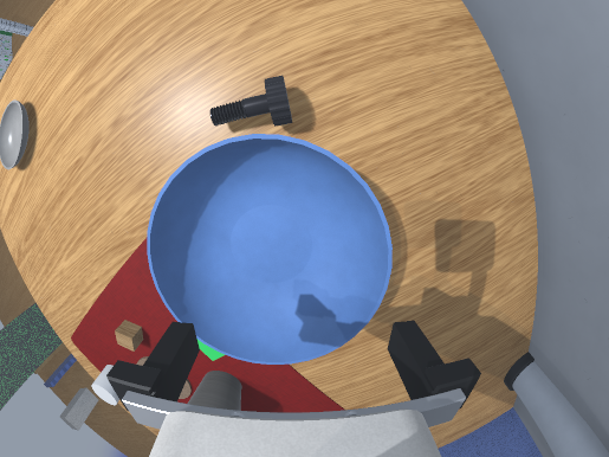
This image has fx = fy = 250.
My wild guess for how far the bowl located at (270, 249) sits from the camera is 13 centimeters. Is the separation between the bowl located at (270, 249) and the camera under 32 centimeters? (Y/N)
Y
